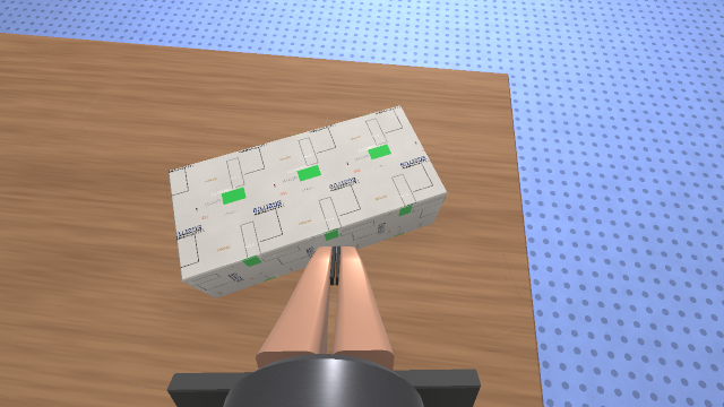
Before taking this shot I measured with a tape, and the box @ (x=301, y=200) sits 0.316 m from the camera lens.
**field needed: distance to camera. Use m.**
0.316

